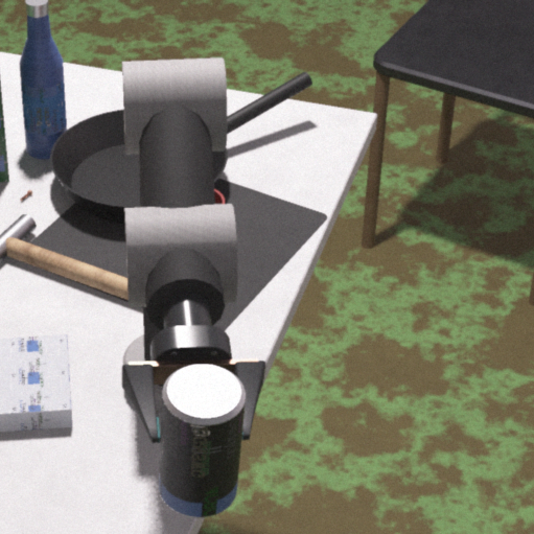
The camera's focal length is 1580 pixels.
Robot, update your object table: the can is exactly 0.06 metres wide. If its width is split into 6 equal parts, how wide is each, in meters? 0.01
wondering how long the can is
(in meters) 0.12
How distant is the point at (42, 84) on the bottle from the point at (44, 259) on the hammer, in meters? 0.26
